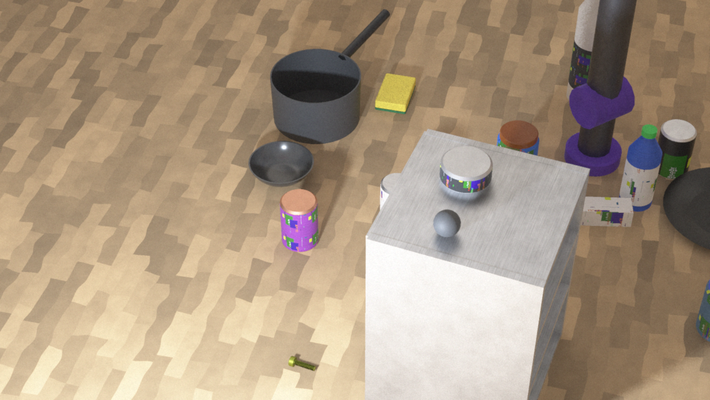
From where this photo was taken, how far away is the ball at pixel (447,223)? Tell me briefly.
Maybe 1.89 m.
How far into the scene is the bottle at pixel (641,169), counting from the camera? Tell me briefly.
Maybe 2.48 m.
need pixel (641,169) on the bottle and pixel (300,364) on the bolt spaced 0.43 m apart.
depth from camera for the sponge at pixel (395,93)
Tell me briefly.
2.81 m from the camera.
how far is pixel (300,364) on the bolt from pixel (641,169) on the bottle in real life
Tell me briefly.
roughly 0.8 m
